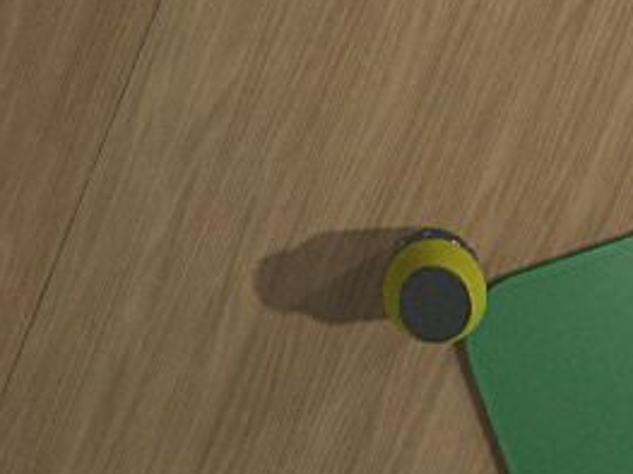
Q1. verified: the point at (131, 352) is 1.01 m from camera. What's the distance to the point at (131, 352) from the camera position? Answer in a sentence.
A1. Relative to the camera, the point at (131, 352) sits at a depth of 1.01 m.

